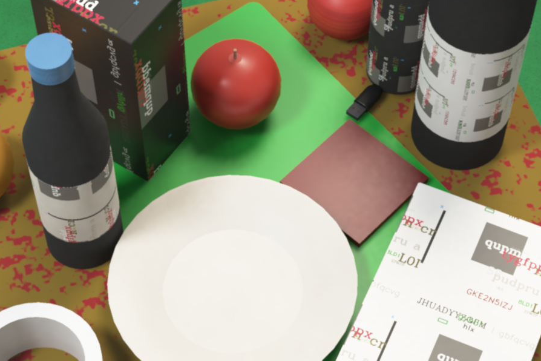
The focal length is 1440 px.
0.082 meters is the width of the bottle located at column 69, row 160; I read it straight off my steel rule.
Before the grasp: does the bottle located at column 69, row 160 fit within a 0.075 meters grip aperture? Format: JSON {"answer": false}
